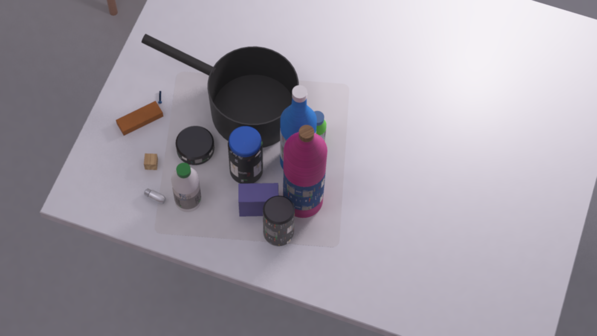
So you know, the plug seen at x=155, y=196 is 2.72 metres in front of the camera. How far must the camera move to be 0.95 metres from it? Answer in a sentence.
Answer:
Going by the figure you gave, it's 1.77 metres.
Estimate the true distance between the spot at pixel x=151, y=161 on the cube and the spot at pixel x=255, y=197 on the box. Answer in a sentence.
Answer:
A straight line from the spot at pixel x=151, y=161 on the cube to the spot at pixel x=255, y=197 on the box would be 0.28 metres long.
